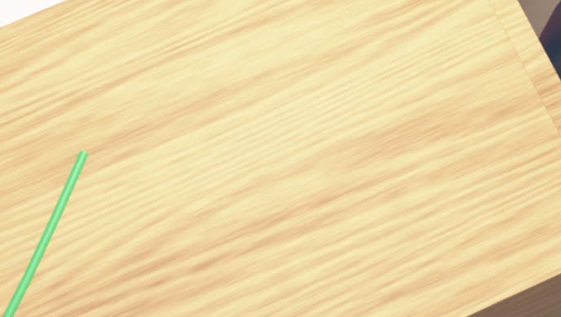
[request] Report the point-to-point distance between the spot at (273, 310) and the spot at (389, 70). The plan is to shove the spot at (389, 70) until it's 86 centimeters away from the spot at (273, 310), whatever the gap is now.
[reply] 11.6 centimeters
